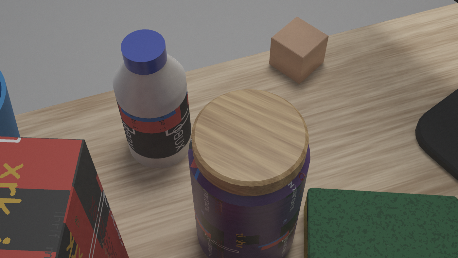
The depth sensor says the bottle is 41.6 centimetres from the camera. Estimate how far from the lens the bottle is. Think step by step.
Distance from the camera ≈ 41.6 cm (given)
No estimate is needed, so the answer is 41.6 cm.
